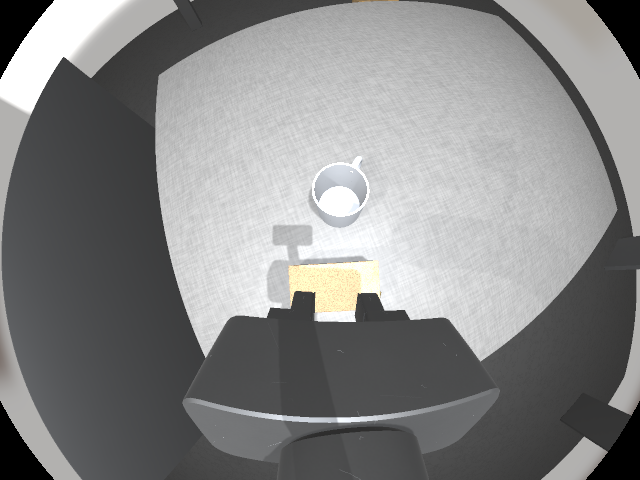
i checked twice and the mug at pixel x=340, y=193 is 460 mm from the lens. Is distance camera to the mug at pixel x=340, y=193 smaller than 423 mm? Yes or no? no
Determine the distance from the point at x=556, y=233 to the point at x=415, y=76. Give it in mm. 653
